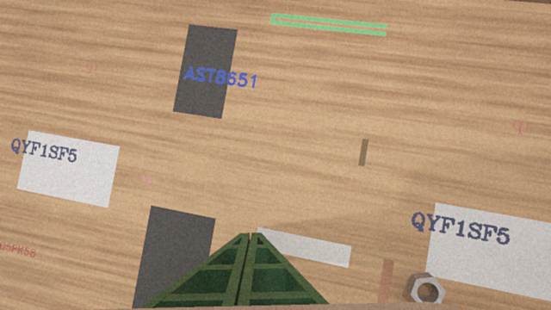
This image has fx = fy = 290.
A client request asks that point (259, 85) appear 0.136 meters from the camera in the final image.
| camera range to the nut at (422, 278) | 0.127 meters. |
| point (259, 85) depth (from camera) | 0.149 meters. |
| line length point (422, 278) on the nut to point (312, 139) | 0.079 meters. |
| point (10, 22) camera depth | 0.17 meters. |
